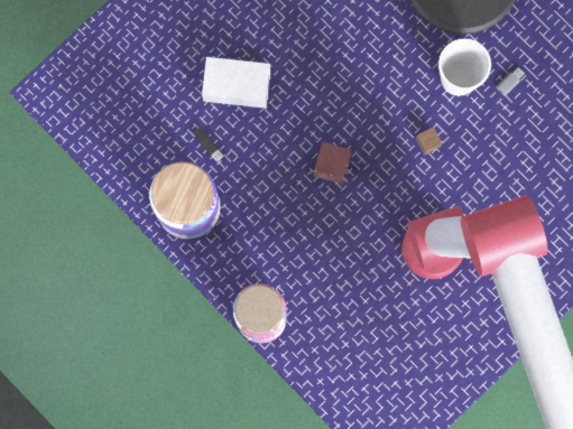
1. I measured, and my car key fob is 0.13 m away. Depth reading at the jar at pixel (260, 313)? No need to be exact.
2 m
